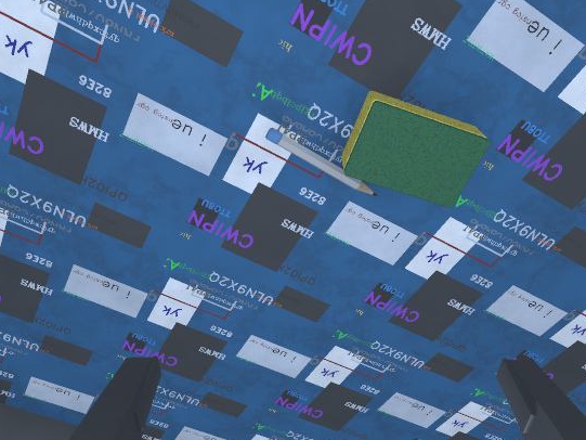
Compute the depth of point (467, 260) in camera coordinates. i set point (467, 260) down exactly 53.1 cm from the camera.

53.1 cm

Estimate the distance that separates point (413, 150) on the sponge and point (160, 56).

About 25.9 cm

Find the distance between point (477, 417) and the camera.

About 70.3 cm

